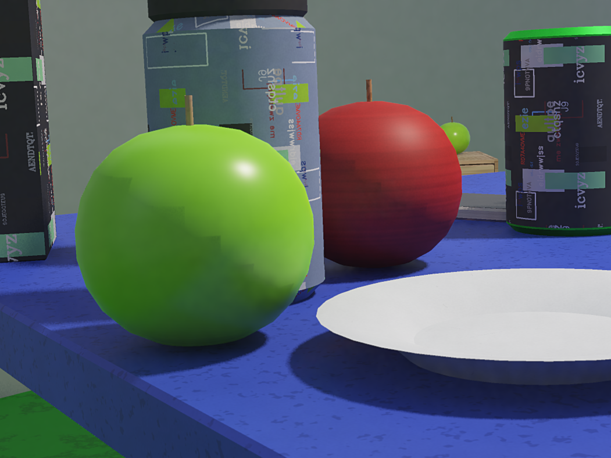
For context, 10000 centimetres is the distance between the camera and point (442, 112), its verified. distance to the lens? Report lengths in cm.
That 10000 centimetres doesn't fit this picture. I'd estimate 442.2 centimetres.

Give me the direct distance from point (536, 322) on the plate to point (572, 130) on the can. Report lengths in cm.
About 23.2 centimetres.

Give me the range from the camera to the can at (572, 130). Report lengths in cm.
About 59 centimetres.

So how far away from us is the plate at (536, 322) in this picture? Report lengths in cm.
About 38.2 centimetres.

